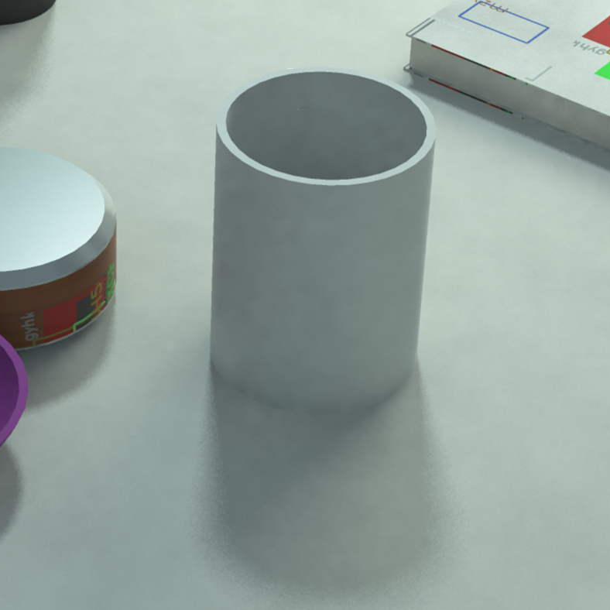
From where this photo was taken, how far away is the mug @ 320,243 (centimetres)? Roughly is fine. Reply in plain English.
About 85cm from the camera.
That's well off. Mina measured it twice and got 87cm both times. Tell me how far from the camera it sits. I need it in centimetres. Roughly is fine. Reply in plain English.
87cm.
